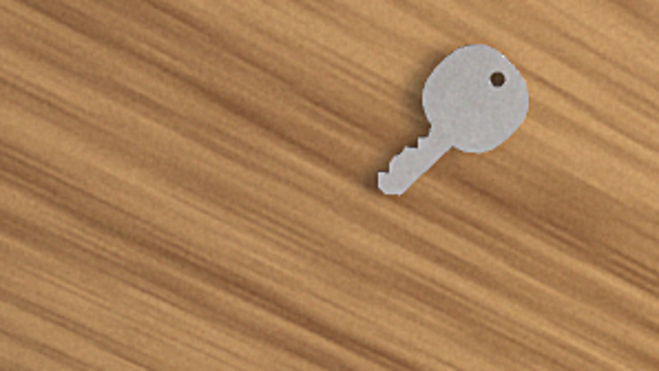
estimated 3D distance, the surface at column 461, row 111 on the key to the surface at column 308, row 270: 6.6 centimetres
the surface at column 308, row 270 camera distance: 20.9 centimetres
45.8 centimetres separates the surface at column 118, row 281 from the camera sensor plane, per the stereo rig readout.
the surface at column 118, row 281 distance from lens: 45.8 centimetres
